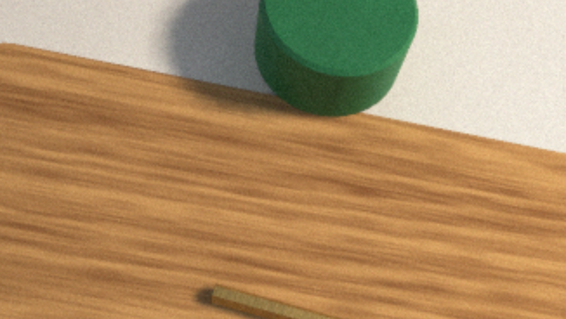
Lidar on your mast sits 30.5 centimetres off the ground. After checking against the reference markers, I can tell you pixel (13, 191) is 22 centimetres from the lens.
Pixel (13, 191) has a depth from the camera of 22 centimetres.
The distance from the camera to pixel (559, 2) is 26.3 centimetres.
